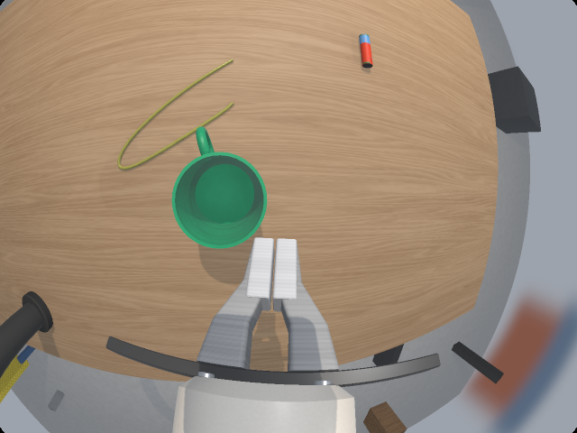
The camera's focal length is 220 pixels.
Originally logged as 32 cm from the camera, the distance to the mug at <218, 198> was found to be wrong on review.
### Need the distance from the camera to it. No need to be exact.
Somewhere near 28 cm.

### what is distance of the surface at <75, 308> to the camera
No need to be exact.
The camera is 24 cm from the surface at <75, 308>.

